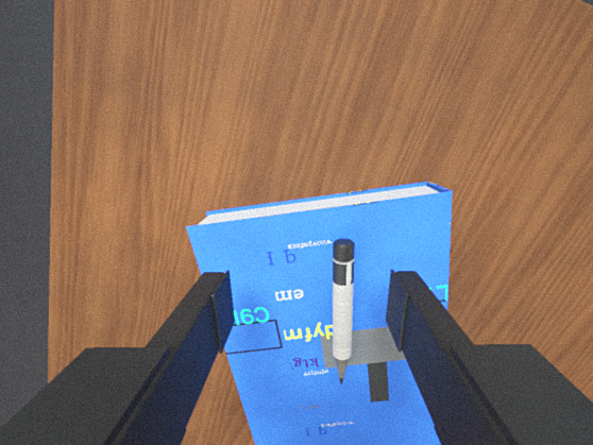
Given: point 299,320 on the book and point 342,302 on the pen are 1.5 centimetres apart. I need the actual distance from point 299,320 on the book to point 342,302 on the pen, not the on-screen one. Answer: 1.5 centimetres.
